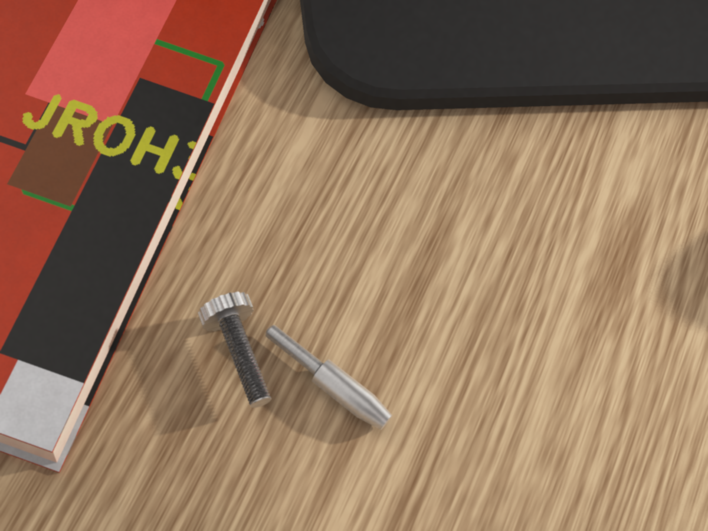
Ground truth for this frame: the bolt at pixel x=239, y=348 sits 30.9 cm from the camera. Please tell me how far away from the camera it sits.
30.9 cm
